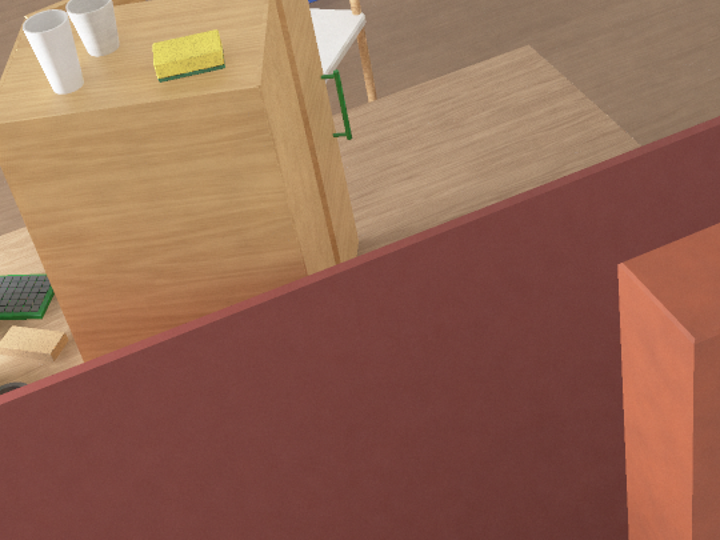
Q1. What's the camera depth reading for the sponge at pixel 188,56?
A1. 6 feet

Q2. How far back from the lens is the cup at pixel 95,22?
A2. 6.2 feet

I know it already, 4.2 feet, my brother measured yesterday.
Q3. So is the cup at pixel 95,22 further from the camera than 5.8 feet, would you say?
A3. no

